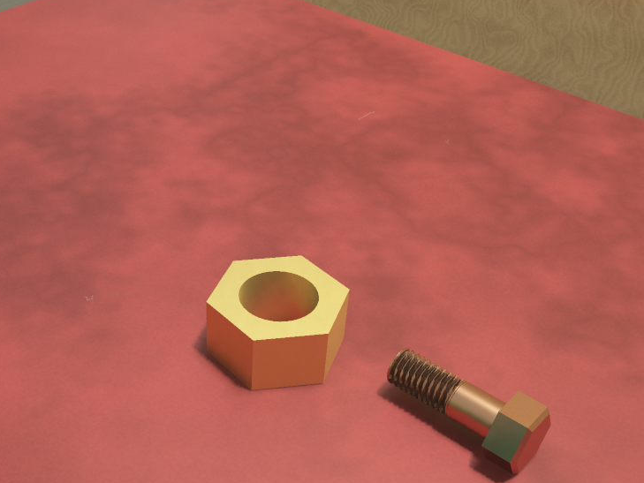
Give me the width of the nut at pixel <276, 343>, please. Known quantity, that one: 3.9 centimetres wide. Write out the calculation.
Physical size ≈ 3.9 cm (your figure)
No estimate is needed, so the answer is 3.9 cm.
